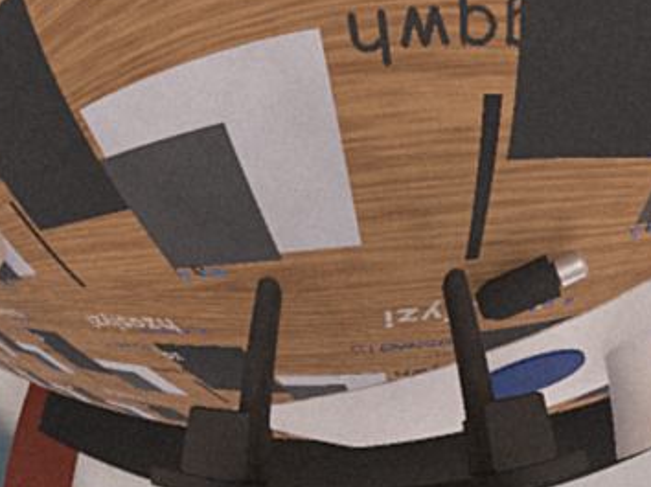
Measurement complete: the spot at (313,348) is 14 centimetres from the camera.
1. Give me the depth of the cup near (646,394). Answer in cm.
about 10.8 centimetres
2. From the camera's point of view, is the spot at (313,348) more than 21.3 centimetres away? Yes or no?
no
